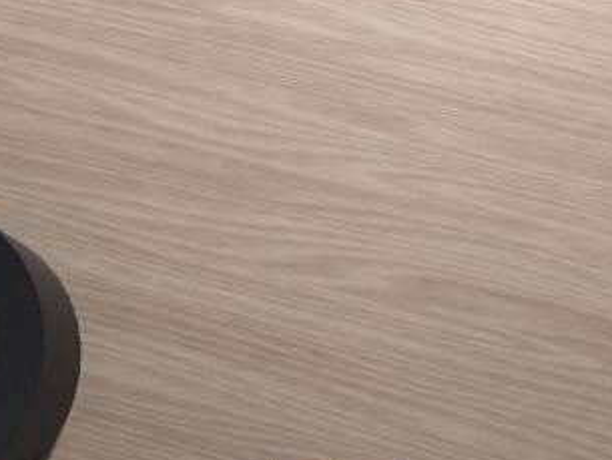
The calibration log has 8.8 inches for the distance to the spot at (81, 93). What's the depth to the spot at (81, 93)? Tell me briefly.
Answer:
From what you told me, 8.8 inches.
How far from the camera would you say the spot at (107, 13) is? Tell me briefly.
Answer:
That's 9.3 inches.
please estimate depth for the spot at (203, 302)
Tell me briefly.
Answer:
That's 7.5 inches.
